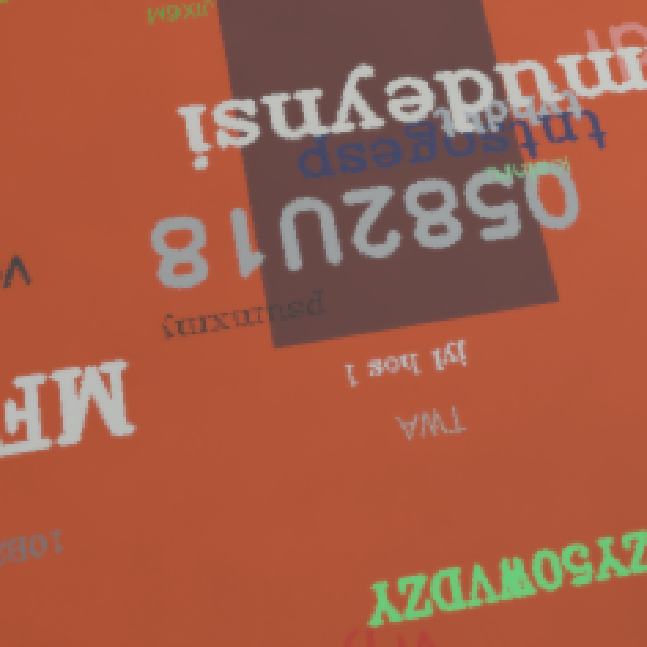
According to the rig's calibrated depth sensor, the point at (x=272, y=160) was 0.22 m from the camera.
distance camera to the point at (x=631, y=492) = 0.2 m
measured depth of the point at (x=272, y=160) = 0.22 m
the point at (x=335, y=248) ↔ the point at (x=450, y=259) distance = 0.02 m
